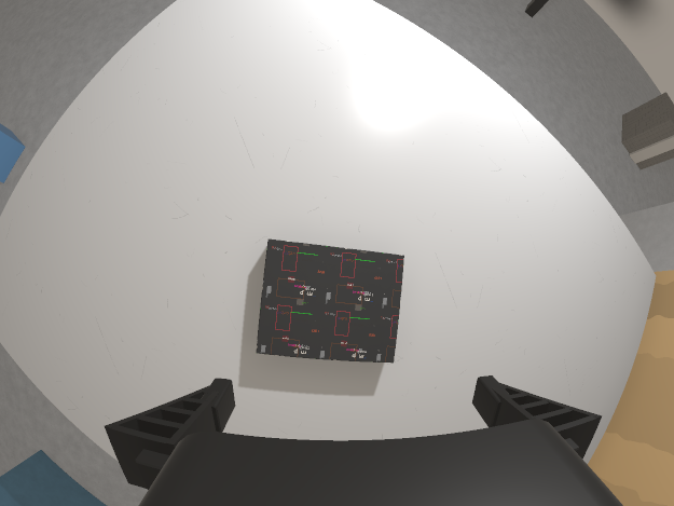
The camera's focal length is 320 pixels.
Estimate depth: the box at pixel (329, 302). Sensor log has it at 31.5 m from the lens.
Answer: Roughly 31.5 cm. The 31.5 m figure must have the wrong number or unit.
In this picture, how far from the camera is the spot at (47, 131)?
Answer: Maybe 107.5 cm.
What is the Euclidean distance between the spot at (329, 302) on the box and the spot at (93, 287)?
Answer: It's about 28 cm.
